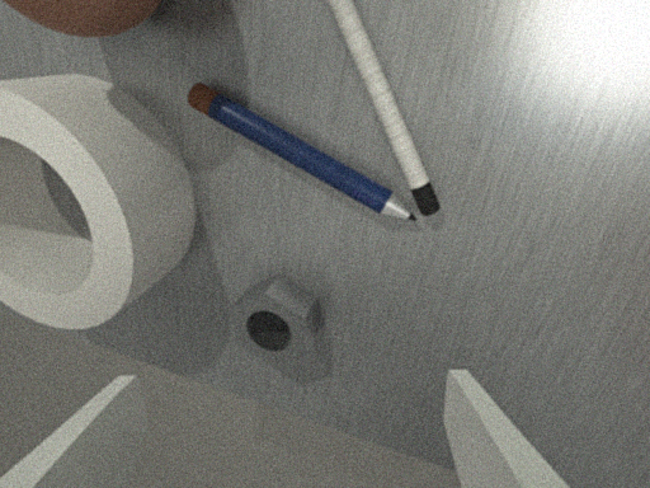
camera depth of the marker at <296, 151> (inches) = 7.1
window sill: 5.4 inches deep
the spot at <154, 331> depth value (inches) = 10.6
